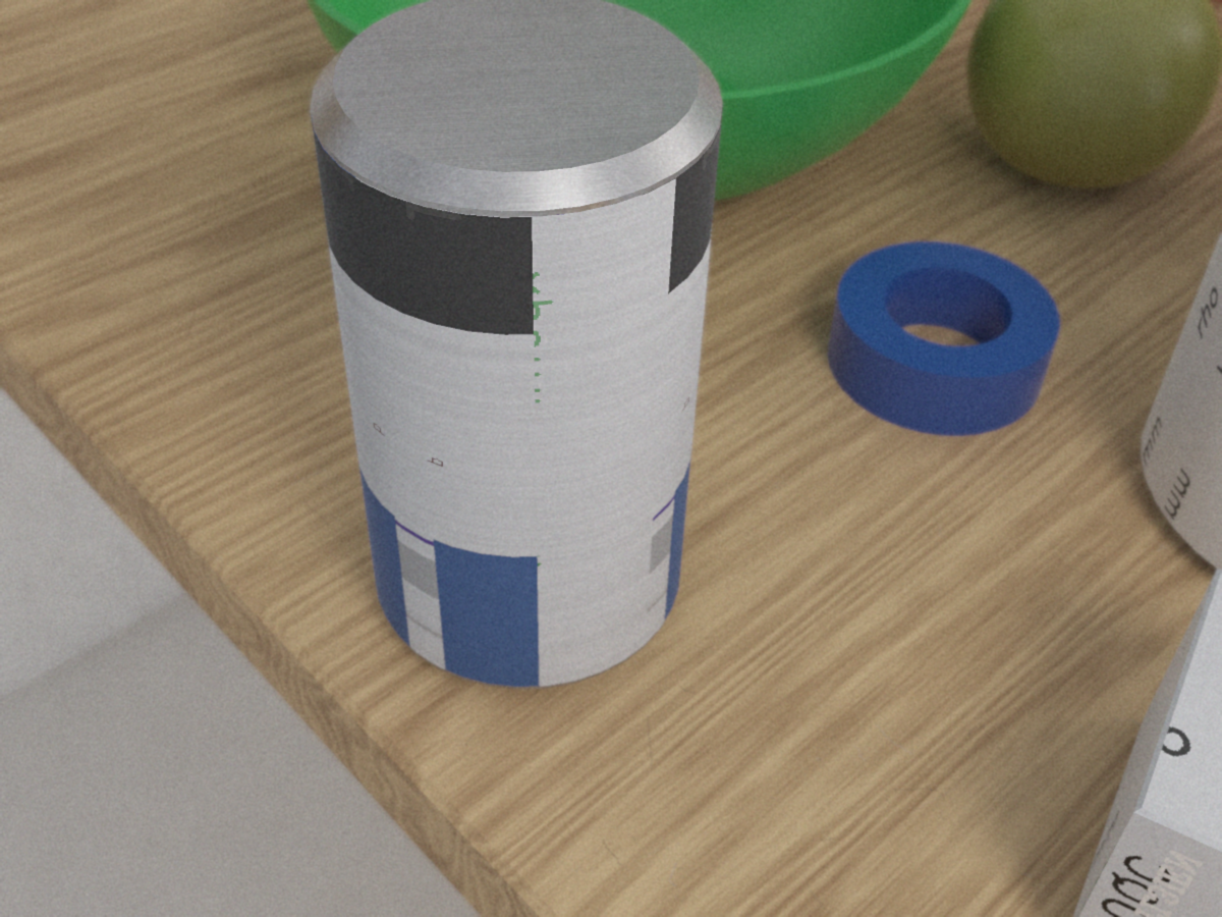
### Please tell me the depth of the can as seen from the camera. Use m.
0.216 m.

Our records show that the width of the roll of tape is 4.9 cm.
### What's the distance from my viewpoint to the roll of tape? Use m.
0.309 m.

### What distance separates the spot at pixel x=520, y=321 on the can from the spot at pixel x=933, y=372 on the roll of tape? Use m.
0.137 m.

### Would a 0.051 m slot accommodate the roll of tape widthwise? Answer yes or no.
Yes.

